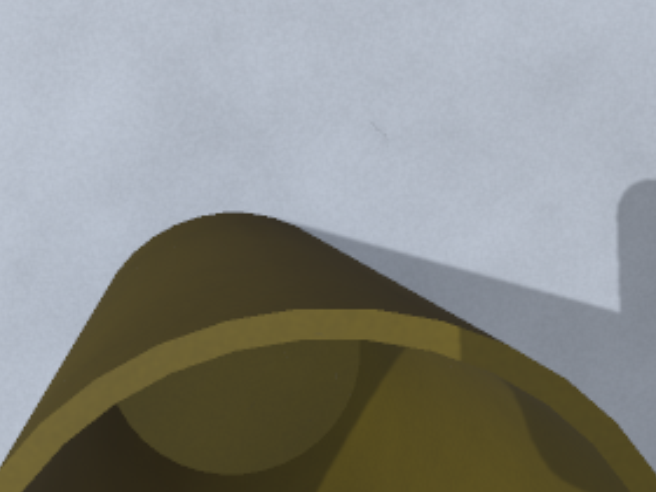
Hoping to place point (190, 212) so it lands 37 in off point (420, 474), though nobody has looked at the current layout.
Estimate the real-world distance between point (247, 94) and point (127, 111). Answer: ~0.9 in
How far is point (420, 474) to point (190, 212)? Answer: ~2.6 in
